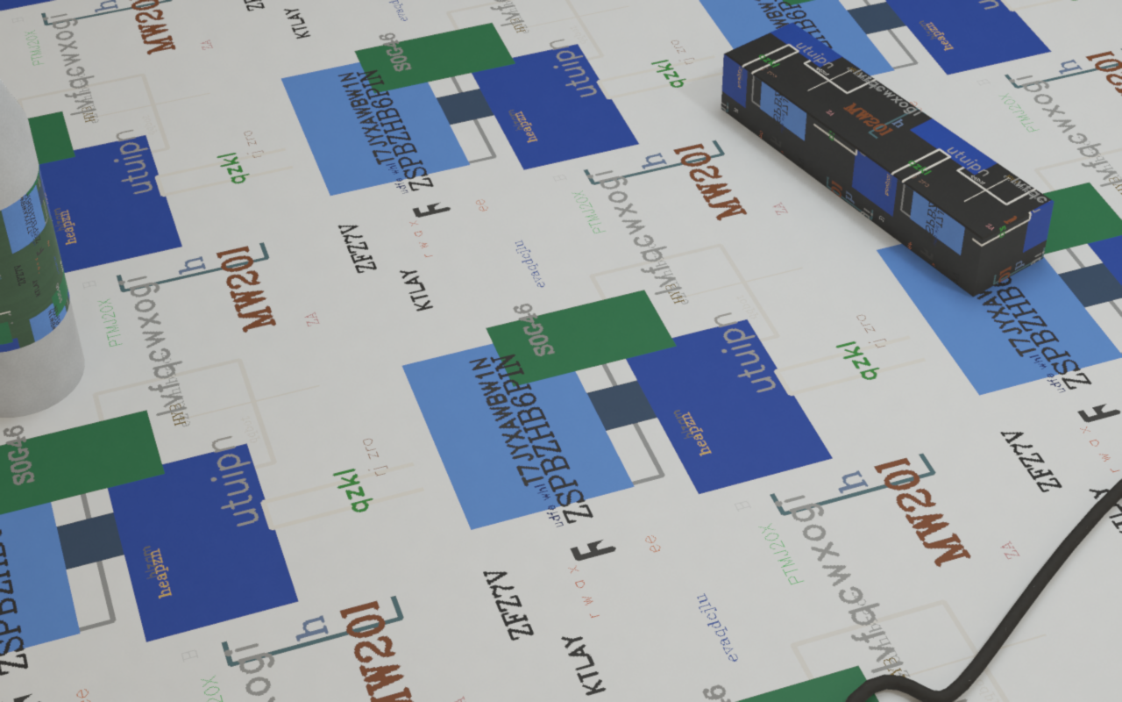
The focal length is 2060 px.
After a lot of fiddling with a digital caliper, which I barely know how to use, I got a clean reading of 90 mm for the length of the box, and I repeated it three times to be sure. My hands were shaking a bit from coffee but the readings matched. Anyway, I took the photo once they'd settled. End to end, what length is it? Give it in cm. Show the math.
Physical size = 9.0 cm (as stated)
There's nothing to calculate: the length is 9.0 cm.
